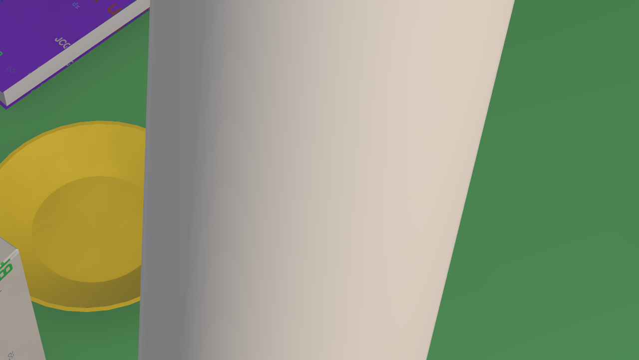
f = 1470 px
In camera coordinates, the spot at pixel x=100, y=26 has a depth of 110.2 cm.
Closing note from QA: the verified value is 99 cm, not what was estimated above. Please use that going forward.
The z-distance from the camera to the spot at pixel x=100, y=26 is 99 cm.
